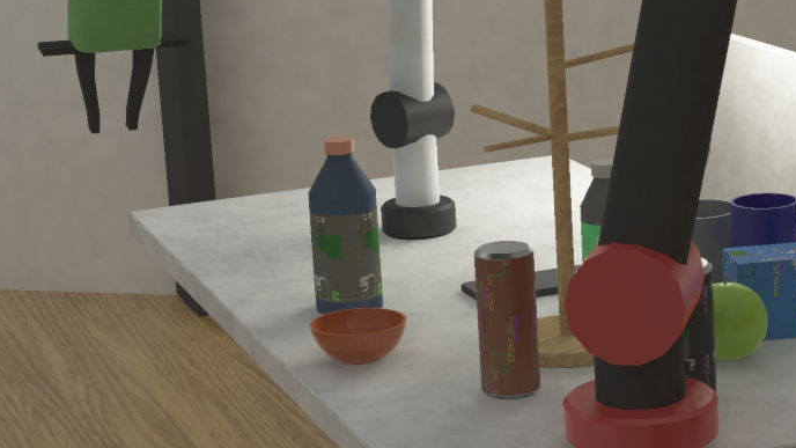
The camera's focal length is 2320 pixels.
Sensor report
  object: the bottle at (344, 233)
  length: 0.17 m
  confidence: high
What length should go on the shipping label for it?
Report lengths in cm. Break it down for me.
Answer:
Physical size ≈ 17.0 cm (given)
So the length is 17.0 cm.
